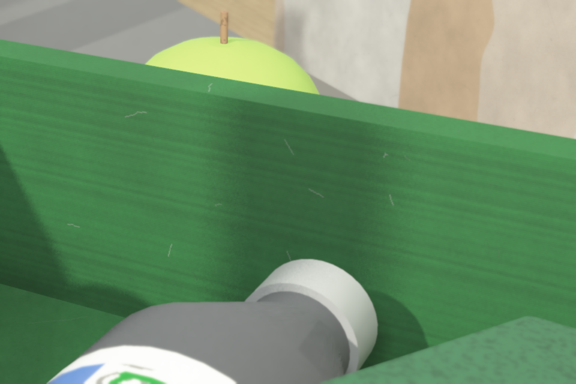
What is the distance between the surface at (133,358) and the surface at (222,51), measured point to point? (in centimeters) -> 17.1 cm
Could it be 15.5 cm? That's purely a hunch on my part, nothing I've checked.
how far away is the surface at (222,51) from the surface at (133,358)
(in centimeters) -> 17.1 cm
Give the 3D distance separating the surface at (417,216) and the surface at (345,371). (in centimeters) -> 4.4 cm
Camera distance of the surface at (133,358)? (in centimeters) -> 17.5 cm
